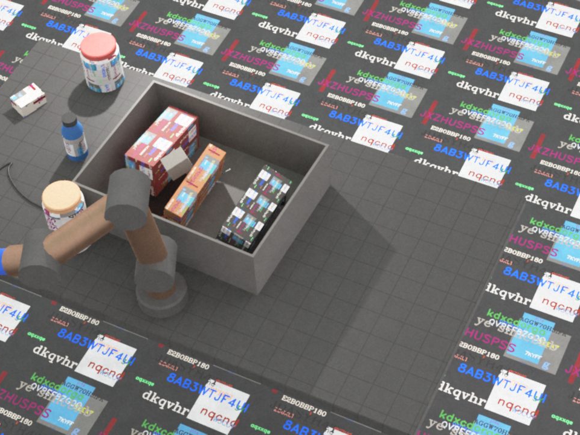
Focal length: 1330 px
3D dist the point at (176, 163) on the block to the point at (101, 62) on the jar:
36 centimetres
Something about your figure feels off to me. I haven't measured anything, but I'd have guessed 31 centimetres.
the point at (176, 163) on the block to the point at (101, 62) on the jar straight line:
36 centimetres
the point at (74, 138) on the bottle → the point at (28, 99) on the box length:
19 centimetres
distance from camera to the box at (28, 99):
279 centimetres
